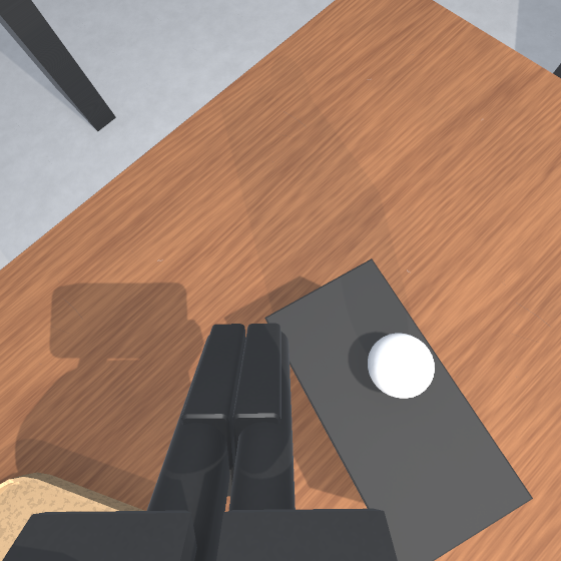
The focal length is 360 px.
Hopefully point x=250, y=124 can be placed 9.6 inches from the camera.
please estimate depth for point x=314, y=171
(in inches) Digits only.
11.2
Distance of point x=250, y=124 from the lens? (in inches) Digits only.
11.8
